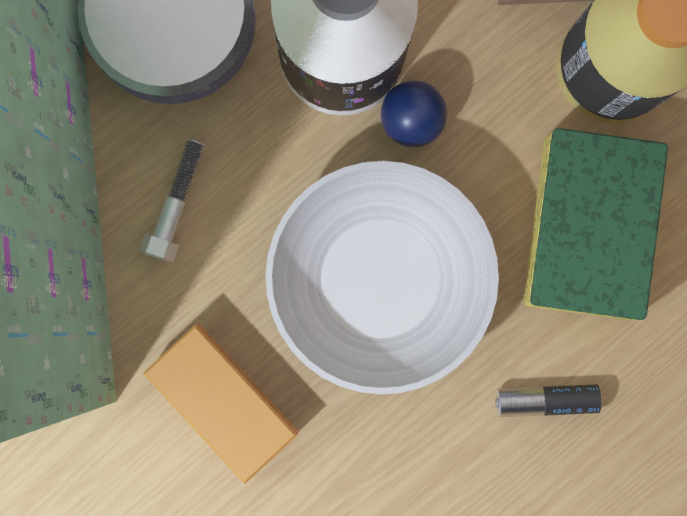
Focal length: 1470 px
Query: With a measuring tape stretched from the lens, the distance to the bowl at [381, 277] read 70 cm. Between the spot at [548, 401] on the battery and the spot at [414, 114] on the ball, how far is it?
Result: 14.8 cm
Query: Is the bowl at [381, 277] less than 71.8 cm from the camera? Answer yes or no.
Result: yes
